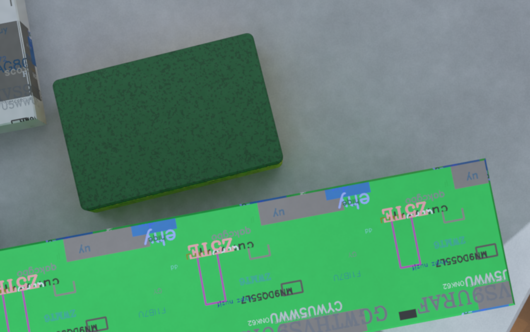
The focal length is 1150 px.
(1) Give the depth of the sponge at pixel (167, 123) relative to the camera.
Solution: Approx. 0.569 m.
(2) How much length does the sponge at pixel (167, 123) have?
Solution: Approx. 0.103 m.
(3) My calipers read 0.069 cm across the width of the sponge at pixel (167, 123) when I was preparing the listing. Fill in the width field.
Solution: That 0.069 cm doesn't fit this picture. I'd estimate 0.069 m.
